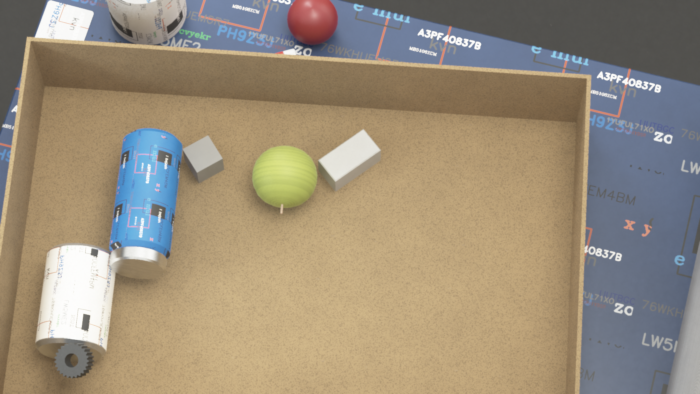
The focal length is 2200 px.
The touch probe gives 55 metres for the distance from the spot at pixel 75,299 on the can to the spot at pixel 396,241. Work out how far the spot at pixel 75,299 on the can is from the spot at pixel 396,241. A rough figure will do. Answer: Roughly 0.4 metres. The 55 metres figure must have the wrong number or unit.
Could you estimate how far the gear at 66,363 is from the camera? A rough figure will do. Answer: approx. 2.2 metres
